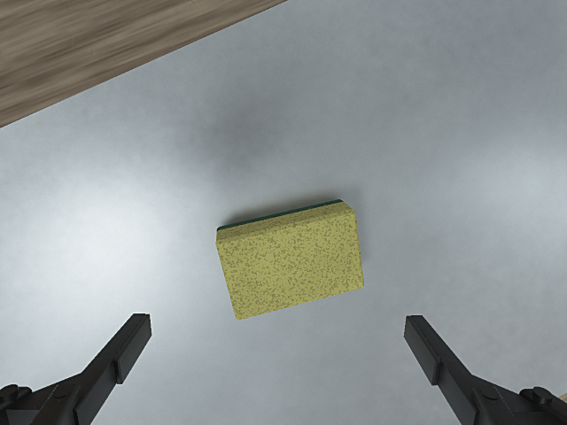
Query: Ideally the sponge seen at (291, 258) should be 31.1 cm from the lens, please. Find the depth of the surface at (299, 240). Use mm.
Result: Around 211mm.
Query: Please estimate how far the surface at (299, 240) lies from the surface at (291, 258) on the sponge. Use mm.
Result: Around 13mm.
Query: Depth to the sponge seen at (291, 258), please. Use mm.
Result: Around 214mm.
